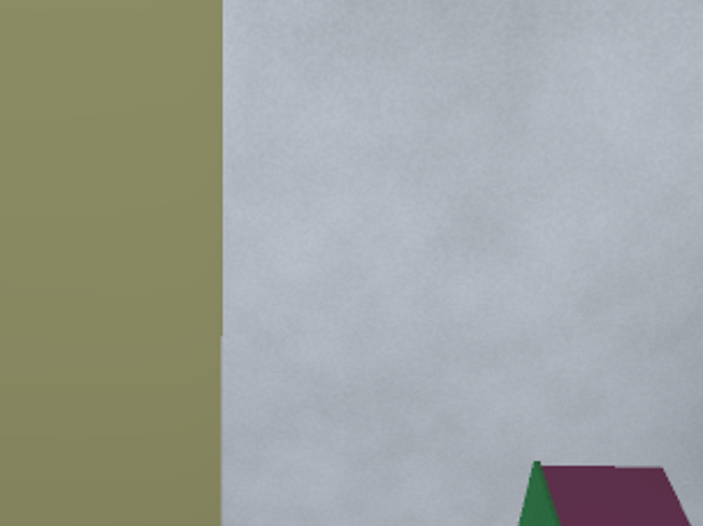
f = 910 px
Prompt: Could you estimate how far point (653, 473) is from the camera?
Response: 102 millimetres

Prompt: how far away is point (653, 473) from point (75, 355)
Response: 140 millimetres

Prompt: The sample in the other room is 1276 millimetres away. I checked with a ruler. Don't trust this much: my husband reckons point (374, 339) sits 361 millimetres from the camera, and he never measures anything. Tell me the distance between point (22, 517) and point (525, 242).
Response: 148 millimetres

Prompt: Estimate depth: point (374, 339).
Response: 203 millimetres

